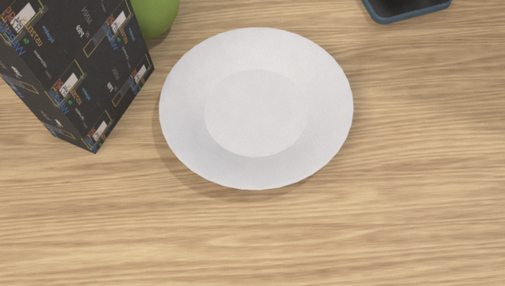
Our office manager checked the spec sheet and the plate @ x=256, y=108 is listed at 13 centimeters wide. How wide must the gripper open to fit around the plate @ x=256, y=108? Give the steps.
Physical size ≈ 13.0 cm, as given
No estimate is needed, so the answer is 13.0 cm.
